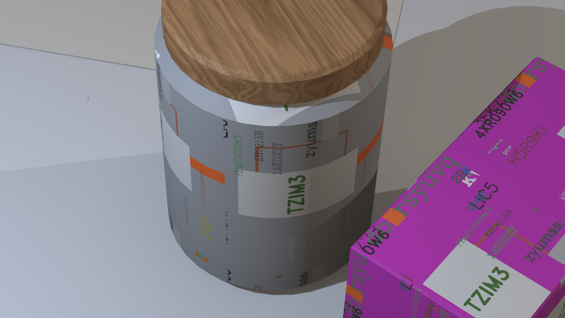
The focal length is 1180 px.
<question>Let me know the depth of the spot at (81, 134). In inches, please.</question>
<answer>Roughly 21.7 inches.</answer>
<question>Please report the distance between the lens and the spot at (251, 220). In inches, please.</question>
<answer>Somewhere near 17.9 inches.</answer>
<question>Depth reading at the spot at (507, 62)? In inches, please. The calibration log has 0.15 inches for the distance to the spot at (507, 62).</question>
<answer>0.15 inches can't be right. It looks like about 23.2 inches.</answer>
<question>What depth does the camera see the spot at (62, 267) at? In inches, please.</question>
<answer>Looks like 19.7 inches.</answer>
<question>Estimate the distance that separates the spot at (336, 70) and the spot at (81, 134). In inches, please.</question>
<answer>Roughly 7.3 inches in a straight line.</answer>
